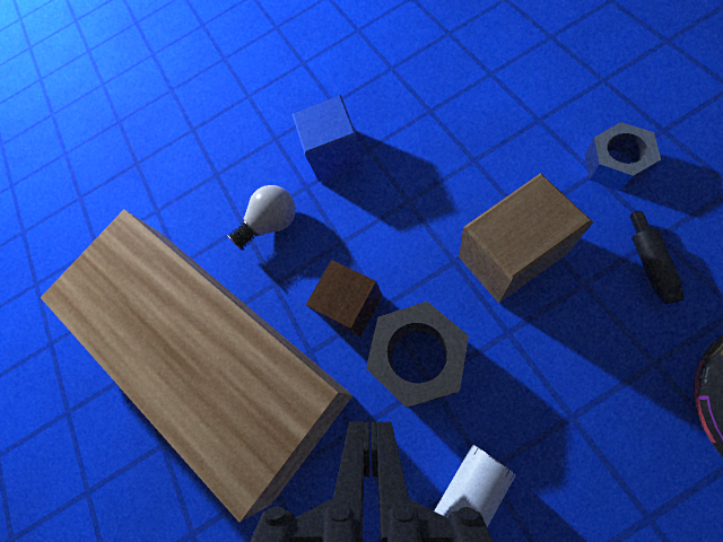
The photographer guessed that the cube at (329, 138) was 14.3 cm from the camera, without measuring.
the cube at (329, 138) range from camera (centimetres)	19.9
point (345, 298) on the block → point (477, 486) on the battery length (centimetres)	8.8
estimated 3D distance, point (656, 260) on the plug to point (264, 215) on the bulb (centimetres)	17.8
